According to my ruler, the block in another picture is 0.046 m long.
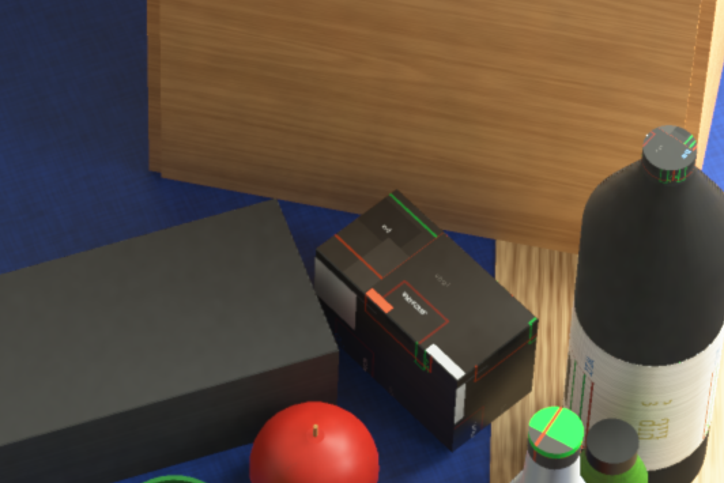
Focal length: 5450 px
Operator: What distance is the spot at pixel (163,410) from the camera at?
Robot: 3.19 m.
